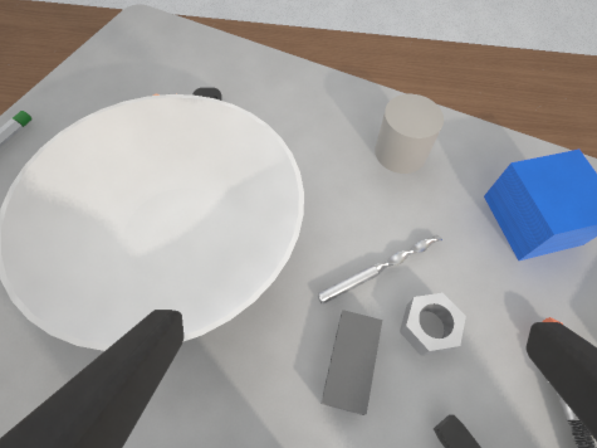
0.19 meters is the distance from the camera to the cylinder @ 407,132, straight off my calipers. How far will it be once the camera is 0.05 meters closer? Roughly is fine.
0.14 meters.
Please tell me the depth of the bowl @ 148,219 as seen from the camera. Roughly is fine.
0.2 meters.
